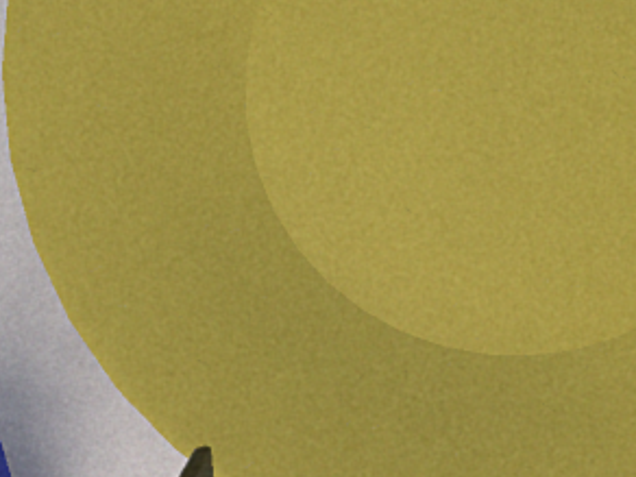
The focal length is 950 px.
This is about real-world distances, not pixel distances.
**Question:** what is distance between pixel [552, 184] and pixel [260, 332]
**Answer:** roughly 2.8 in

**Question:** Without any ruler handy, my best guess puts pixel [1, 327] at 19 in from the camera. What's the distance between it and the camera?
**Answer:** 9.3 in from the camera.

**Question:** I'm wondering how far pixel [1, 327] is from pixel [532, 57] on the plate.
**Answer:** Around 5.4 in.

